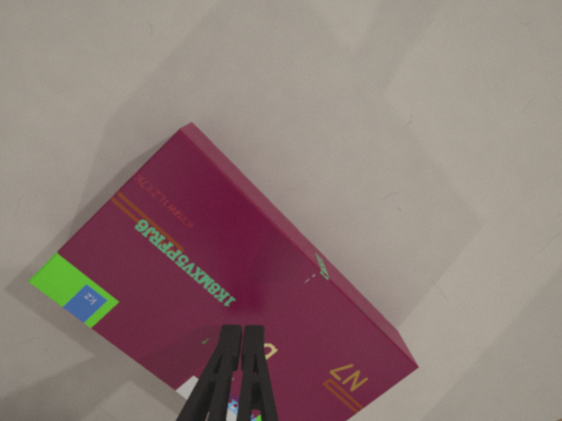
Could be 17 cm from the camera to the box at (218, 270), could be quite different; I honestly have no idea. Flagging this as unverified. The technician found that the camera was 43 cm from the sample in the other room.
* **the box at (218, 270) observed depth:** 13 cm
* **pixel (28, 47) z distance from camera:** 13 cm
